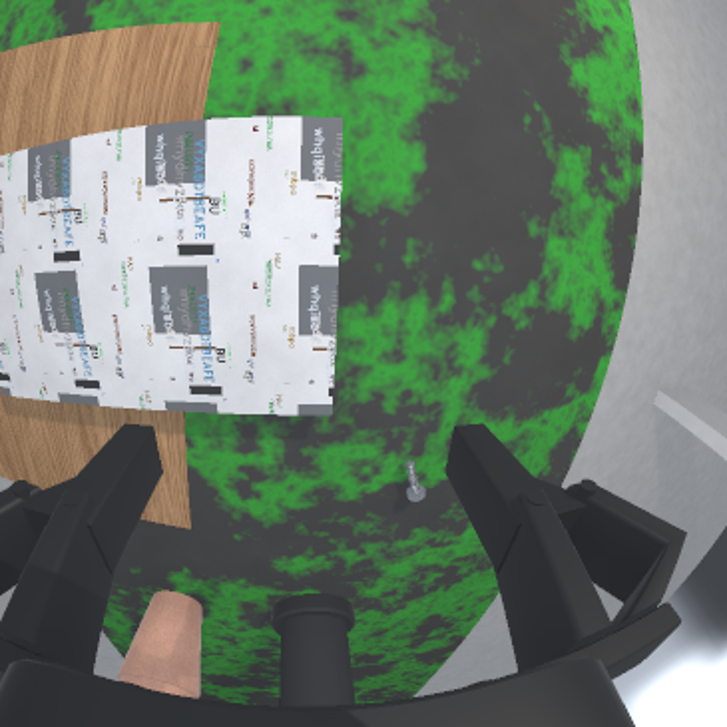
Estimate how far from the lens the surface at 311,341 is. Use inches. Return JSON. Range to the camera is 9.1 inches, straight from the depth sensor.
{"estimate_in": 9.1}
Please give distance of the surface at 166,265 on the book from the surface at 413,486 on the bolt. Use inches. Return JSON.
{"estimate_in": 10}
